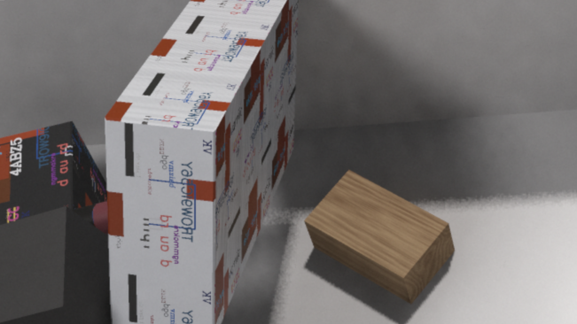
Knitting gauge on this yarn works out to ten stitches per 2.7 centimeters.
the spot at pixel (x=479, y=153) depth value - 68 centimeters.
